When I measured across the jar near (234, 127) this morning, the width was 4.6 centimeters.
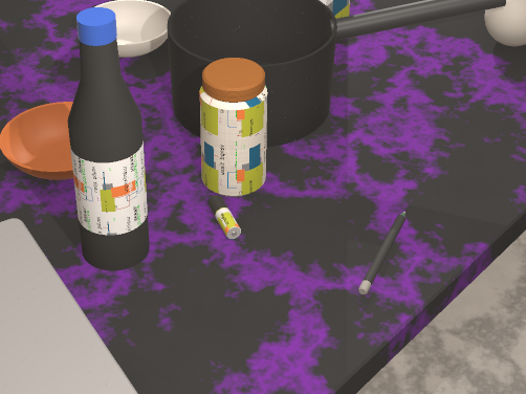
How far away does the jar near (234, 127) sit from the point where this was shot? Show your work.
Actual size ≈ 4.6 cm (your figure)
Edge pixels: (200, 127), (266, 127)
Size in pixels = 266 - 200 = 66 px
Focal length ≈ 1100 px
Distance = focal length * actual size / size in pixels = 1100 * 4.6 / 66 = 76.7 cm
